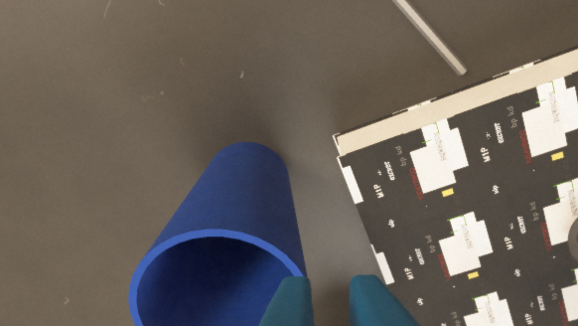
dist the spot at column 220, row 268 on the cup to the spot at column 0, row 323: 0.193 meters
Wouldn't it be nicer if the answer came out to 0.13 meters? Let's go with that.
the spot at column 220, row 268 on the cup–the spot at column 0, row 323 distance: 0.193 meters
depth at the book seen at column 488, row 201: 0.25 meters
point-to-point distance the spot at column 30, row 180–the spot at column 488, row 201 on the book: 0.259 meters
